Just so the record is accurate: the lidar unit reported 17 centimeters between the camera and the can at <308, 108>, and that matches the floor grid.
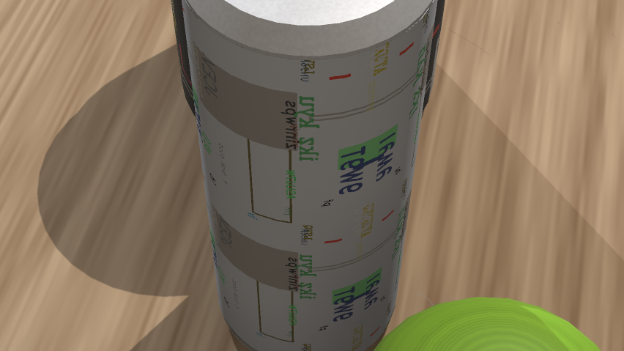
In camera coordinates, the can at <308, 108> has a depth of 17 centimeters.
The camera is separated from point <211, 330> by 25 centimeters.
